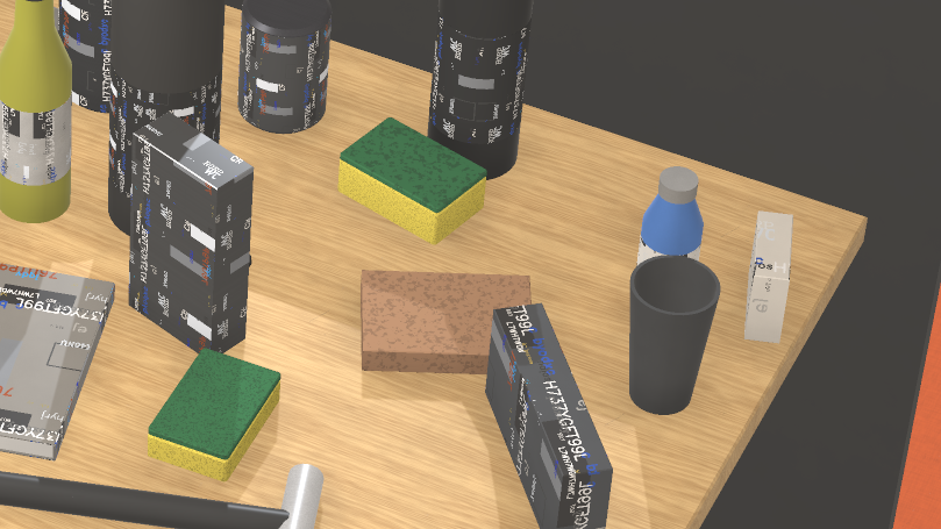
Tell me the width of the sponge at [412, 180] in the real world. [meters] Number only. 0.08
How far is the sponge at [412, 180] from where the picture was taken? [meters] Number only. 3.22
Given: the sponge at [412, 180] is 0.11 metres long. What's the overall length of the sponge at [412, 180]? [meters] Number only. 0.11
